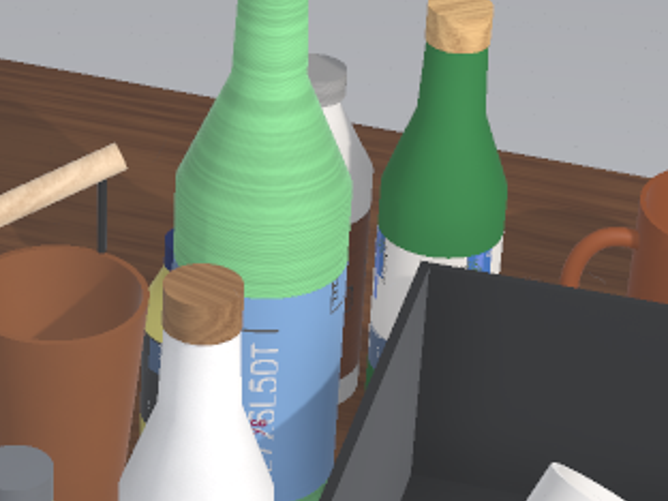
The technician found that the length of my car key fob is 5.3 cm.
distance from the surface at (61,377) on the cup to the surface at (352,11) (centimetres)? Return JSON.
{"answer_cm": 223.4}
